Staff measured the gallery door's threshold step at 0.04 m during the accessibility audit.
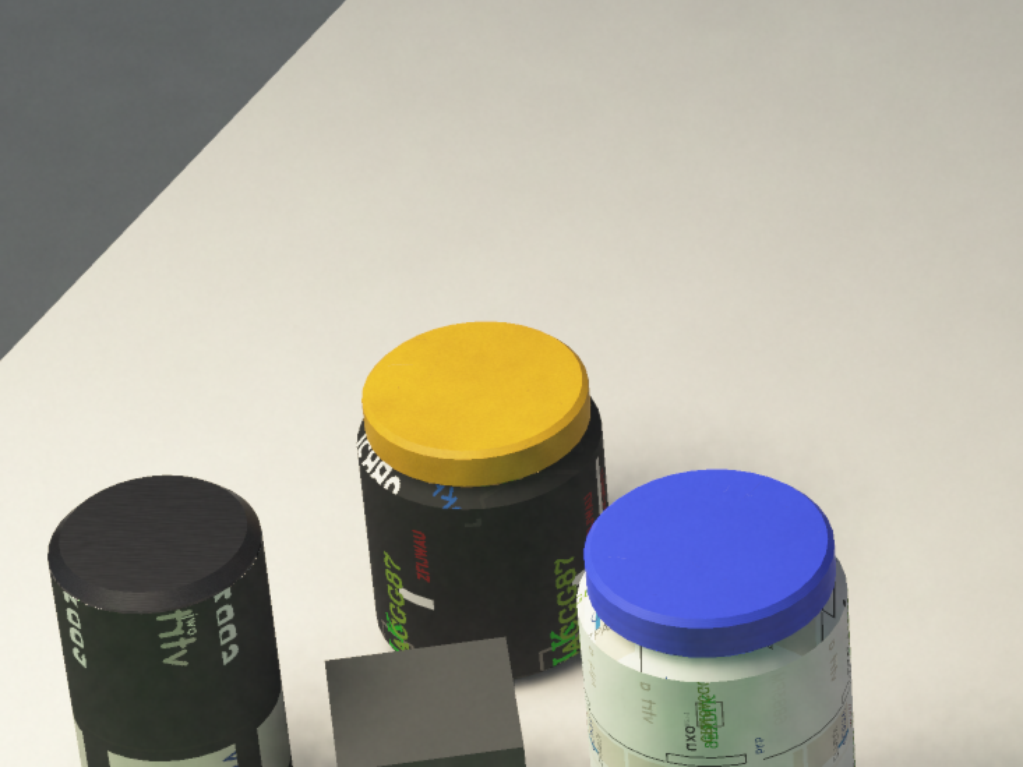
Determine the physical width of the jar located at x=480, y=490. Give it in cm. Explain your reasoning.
Distance ≈ 161.7 cm
Edges: (364, 510), (607, 491)
Apparent size = √((607 - 364)² + (510 - 491)²) = 244 px
Focal length ≈ 4910 px
Real size = distance × apparent size / focal length = 161.7 × 244 / 4910 = 8.0 cm
